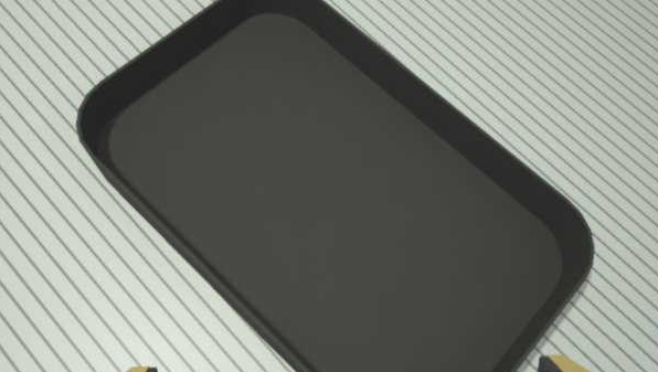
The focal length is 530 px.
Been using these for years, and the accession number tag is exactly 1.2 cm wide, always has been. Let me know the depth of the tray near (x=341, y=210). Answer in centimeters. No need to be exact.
36 cm
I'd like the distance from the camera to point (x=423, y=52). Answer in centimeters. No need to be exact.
42 cm
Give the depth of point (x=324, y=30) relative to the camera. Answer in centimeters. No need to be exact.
40 cm
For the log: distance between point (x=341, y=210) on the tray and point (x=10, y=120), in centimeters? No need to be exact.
23 cm
